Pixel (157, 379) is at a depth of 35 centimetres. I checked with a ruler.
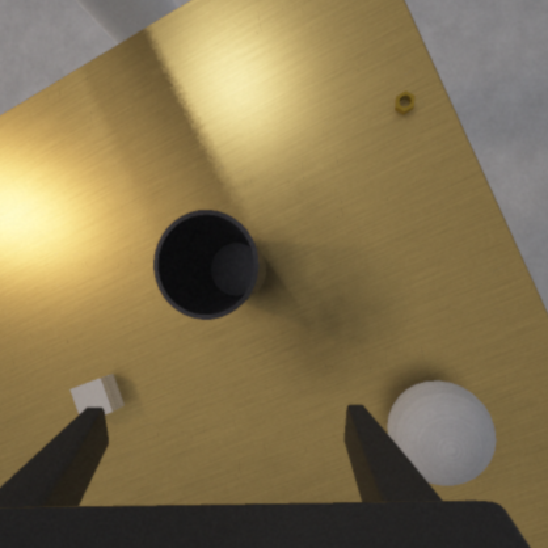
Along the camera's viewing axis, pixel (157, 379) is 35 centimetres out.
